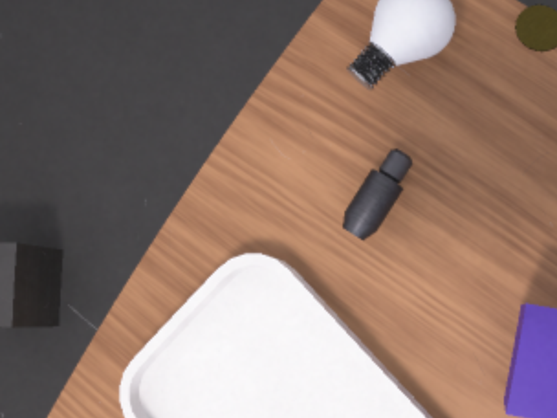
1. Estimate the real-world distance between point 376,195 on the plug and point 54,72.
about 21.2 centimetres
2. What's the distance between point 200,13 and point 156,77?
about 4.2 centimetres
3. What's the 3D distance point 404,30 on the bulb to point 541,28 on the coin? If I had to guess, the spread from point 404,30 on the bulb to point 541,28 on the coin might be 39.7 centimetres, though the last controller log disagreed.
about 7.2 centimetres
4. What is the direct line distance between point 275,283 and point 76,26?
about 19.9 centimetres
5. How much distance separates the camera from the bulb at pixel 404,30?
about 30 centimetres
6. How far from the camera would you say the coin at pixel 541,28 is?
about 31.3 centimetres
